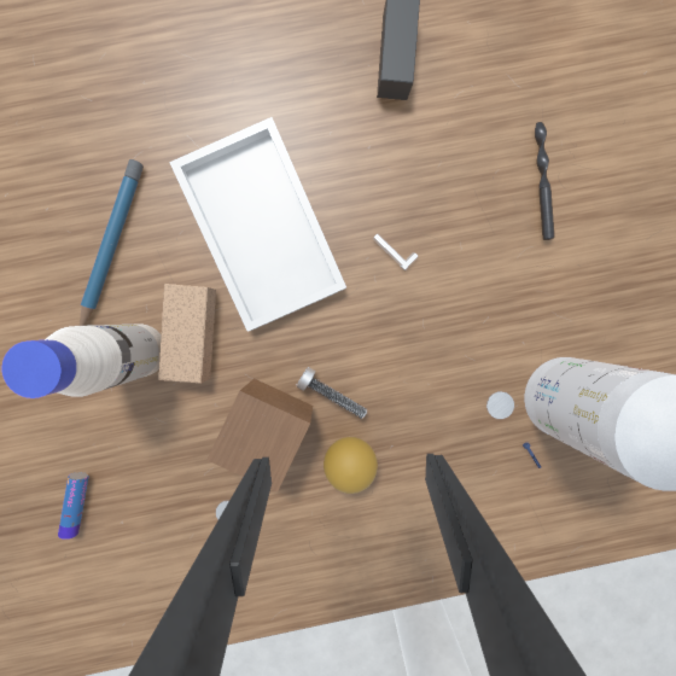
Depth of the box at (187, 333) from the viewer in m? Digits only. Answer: 0.294
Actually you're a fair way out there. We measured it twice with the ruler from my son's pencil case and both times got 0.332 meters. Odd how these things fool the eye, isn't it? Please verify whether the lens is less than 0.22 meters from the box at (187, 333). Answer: no
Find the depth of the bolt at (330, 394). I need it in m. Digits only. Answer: 0.352
